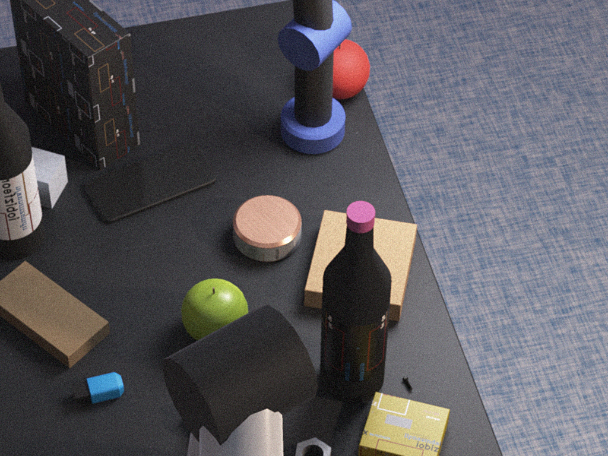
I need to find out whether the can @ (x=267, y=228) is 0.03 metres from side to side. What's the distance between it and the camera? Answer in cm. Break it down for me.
Physical span ≈ 8.4 cm
Edge pixels: (233, 228), (301, 228)
Span in the image = 301 - 233 = 68 px
Focal length ≈ 1820 px
Depth = focal length × physical span / span in the image = 1820 × 8.4 / 68 = 224.8 cm
